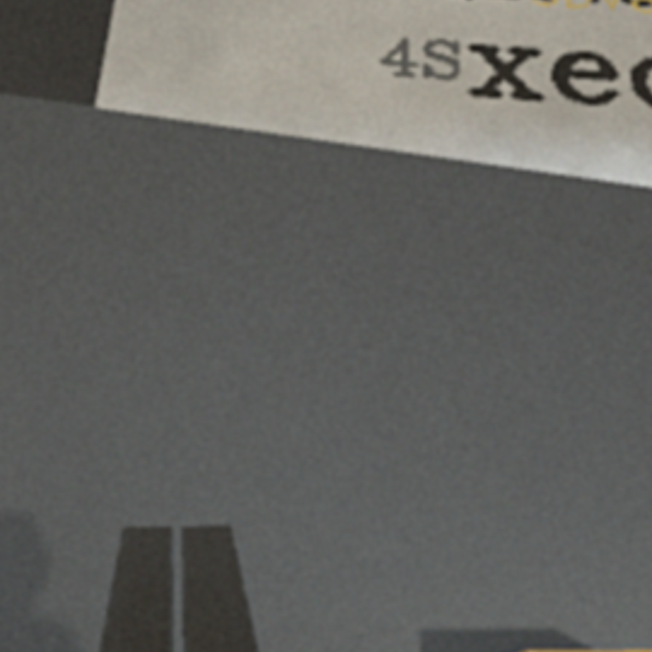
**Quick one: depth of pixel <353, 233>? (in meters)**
0.202 m.

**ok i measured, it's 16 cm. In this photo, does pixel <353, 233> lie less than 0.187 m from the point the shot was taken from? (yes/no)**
Yes.

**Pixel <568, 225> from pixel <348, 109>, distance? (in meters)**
0.044 m.

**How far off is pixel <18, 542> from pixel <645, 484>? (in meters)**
0.094 m.

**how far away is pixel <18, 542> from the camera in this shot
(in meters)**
0.13 m.

